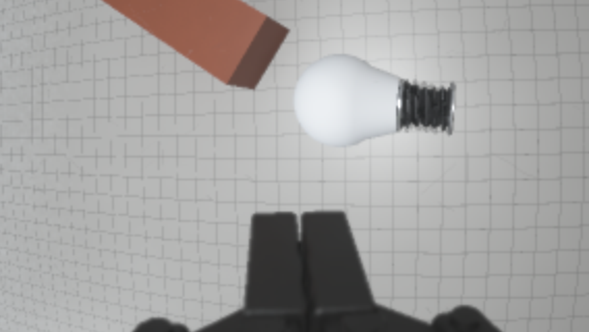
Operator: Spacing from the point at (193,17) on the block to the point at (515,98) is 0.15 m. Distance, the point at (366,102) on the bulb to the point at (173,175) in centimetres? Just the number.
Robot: 11.8
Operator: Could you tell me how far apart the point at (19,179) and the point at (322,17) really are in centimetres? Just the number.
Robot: 22.4
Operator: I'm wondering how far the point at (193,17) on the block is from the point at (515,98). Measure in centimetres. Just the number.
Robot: 15
